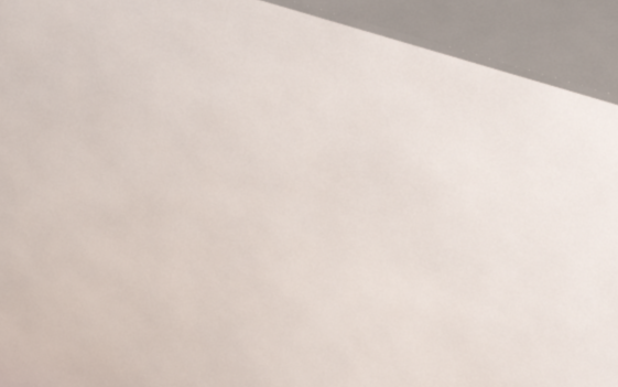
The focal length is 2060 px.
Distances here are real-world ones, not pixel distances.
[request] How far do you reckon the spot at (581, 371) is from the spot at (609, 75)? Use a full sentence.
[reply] The vector from the spot at (581, 371) to the spot at (609, 75) has a length of 116 millimetres.
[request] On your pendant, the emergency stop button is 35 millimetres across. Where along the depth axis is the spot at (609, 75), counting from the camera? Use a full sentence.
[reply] The spot at (609, 75) has a depth from the camera of 620 millimetres.
